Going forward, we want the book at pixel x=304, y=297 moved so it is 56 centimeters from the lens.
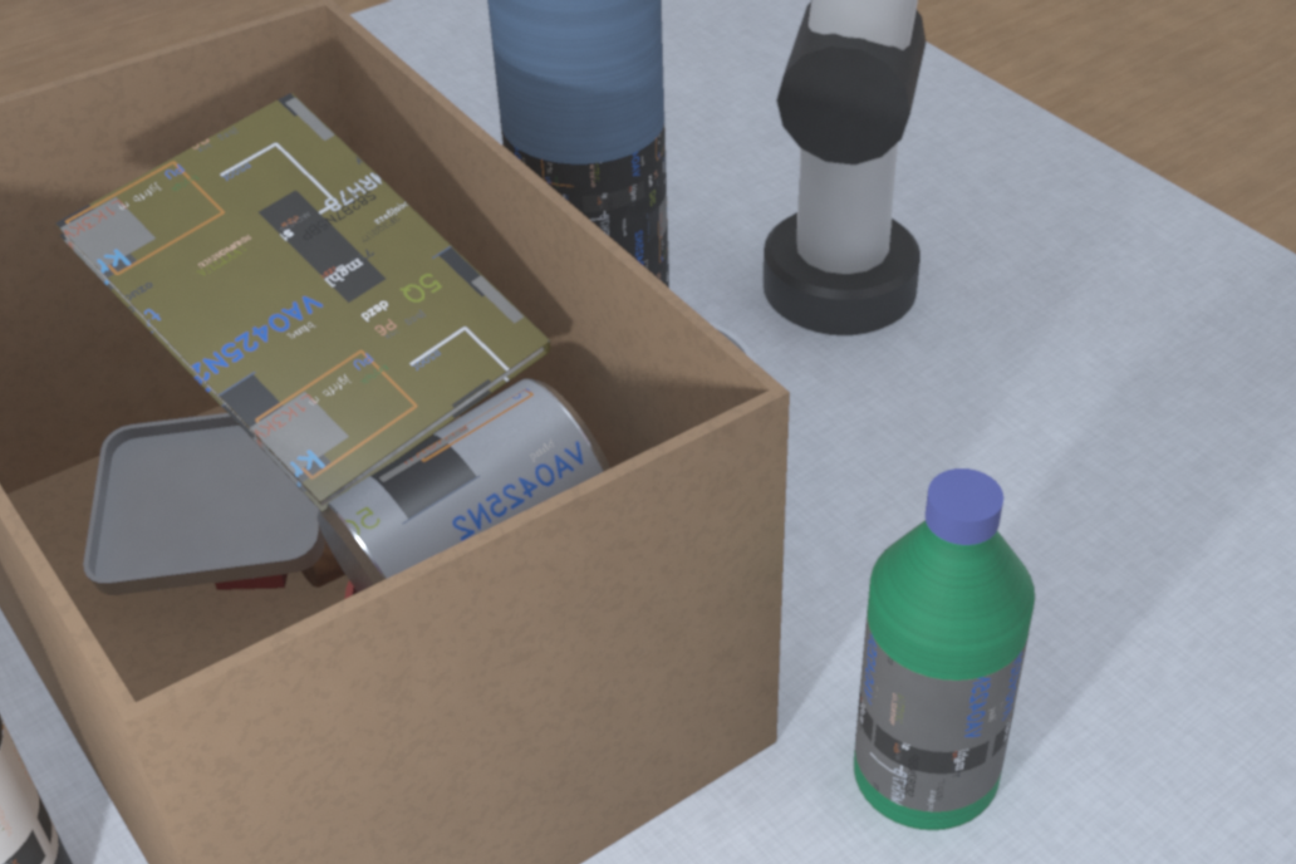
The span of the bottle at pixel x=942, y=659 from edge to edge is 6.6 centimeters.
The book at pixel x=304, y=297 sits 71.3 centimeters from the camera.
